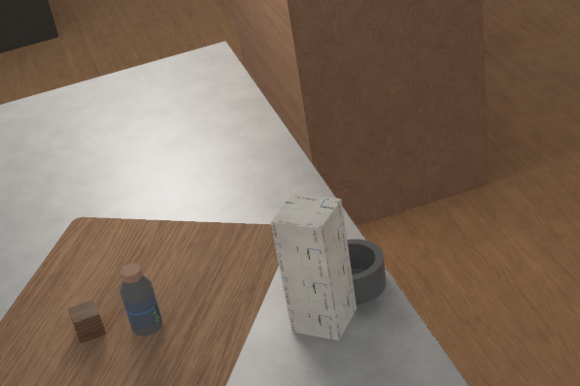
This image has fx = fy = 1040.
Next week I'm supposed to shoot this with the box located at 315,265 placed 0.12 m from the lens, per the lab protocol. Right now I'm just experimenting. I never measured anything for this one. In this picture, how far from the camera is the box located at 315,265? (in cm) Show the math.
Physical span ≈ 20.9 cm
Endpoints: (303, 194), (323, 336)
Span in pixels = √((323 - 303)² + (336 - 194)²) = 143 px
Distance = focal length × physical span / span in pixels = 1040 × 20.9 / 143 = 152.0 cm
